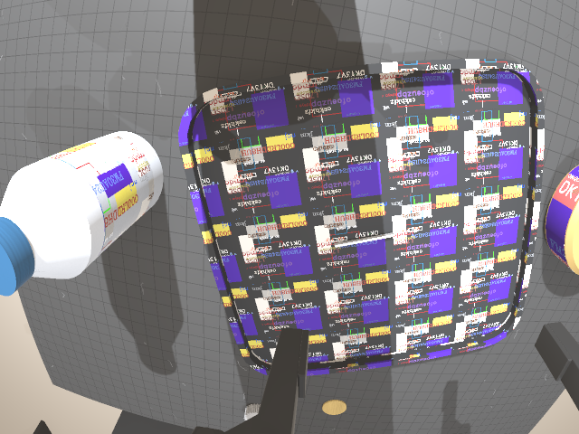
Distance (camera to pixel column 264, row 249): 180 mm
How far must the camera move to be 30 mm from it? 150 mm
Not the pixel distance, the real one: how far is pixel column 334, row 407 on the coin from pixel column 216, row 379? 87 mm
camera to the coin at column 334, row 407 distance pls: 228 mm
